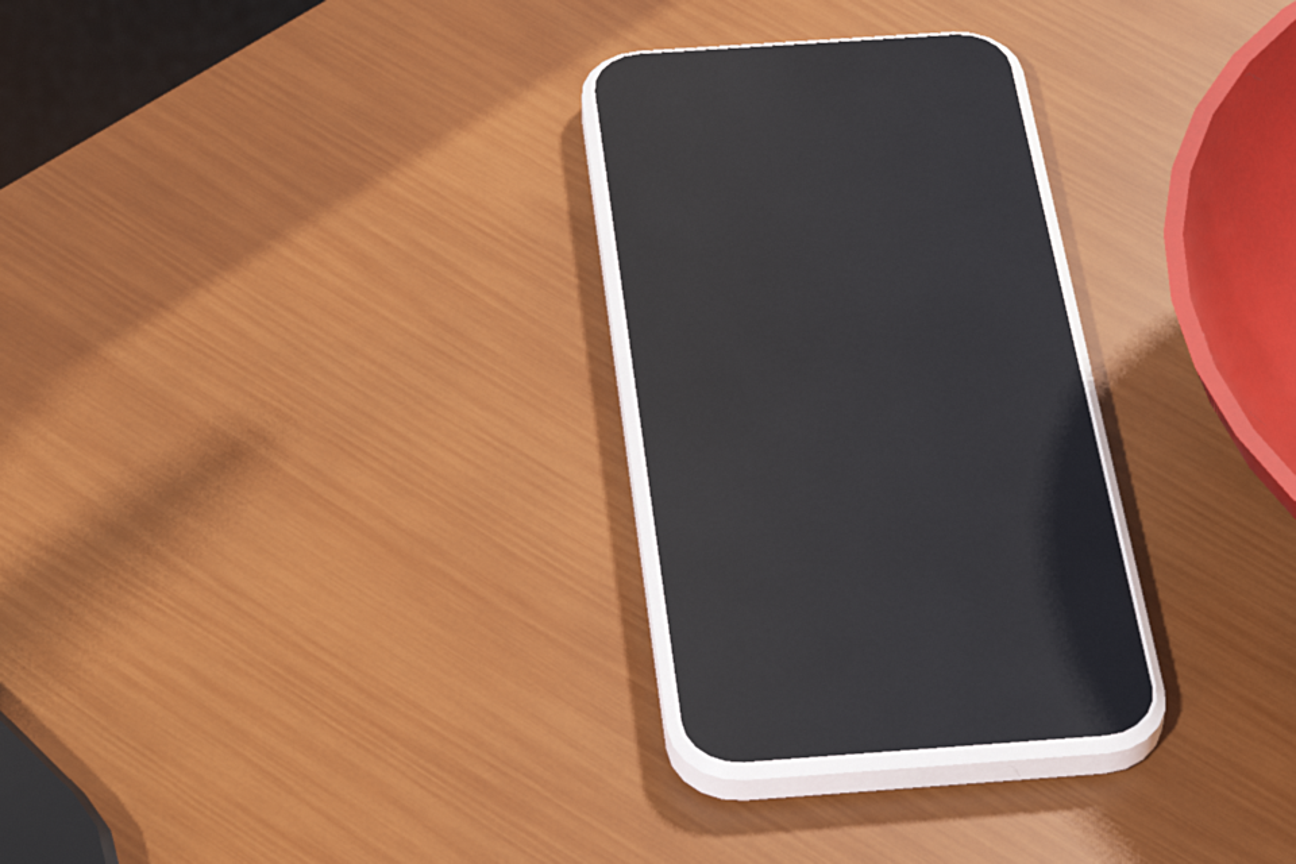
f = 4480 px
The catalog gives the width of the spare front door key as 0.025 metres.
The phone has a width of 0.076 metres.
